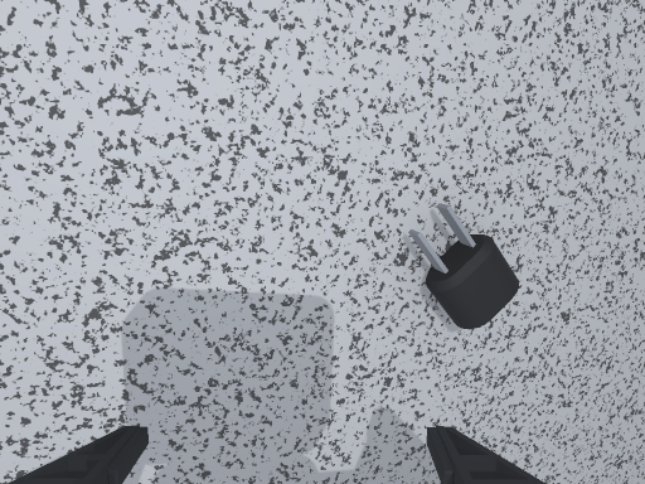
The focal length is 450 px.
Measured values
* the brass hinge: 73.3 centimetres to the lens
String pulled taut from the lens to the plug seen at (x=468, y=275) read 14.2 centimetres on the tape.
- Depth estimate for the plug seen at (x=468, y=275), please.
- 14.2 centimetres.
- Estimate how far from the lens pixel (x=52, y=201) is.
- About 11.4 centimetres.
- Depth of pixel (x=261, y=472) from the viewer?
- About 15.3 centimetres.
